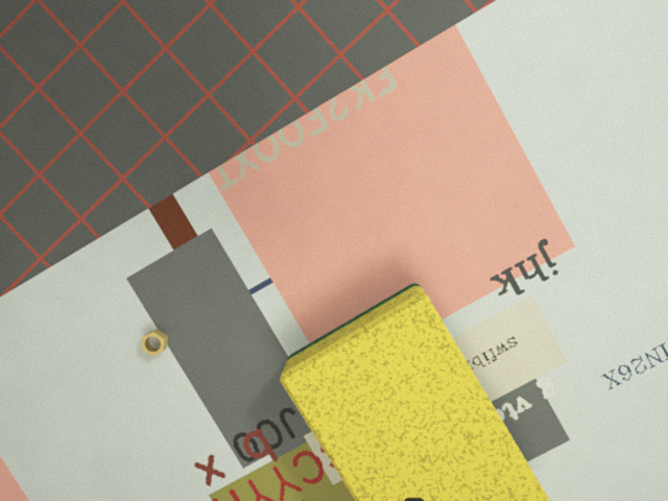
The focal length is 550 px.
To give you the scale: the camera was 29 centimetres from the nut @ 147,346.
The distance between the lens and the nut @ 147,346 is 29 centimetres.
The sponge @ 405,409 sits 25.8 centimetres from the camera.
